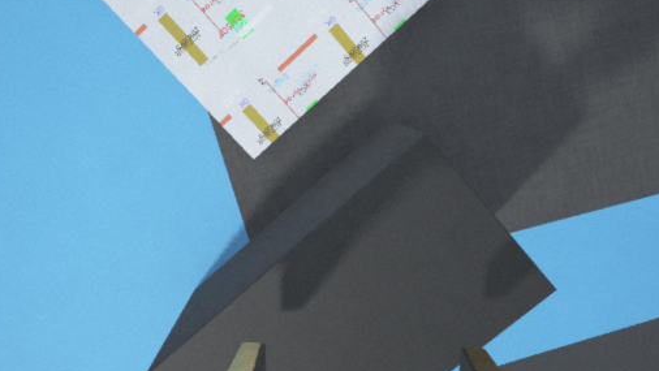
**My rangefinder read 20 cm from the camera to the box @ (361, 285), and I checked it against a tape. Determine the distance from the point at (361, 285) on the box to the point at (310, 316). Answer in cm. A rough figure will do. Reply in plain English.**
I get 3 cm.

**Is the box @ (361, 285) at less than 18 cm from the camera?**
no

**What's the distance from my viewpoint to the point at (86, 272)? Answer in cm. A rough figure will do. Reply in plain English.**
29 cm from the camera.

